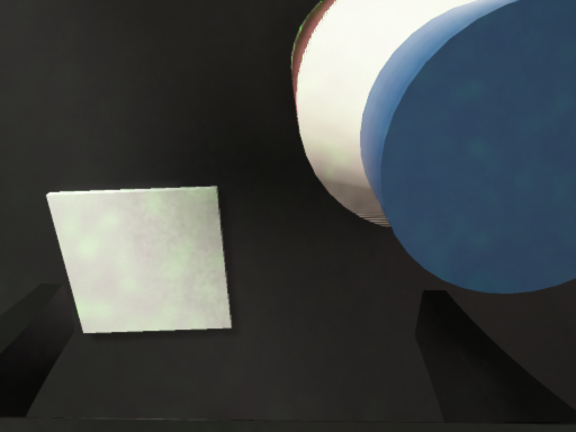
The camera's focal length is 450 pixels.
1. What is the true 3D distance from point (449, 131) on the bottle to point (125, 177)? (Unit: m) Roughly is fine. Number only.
0.13
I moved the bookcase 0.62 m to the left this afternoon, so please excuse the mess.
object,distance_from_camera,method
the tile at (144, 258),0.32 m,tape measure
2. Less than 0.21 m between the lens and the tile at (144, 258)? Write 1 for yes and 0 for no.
0
